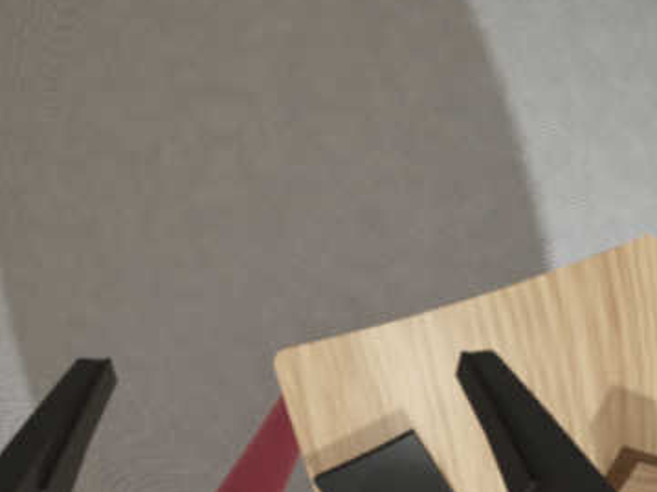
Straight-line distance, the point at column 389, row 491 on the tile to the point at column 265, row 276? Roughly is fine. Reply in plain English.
Roughly 98 centimeters.
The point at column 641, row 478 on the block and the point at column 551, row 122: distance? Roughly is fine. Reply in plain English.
The distance is about 106 centimeters.
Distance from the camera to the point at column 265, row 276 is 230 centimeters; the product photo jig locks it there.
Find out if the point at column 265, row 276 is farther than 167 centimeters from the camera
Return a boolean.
true
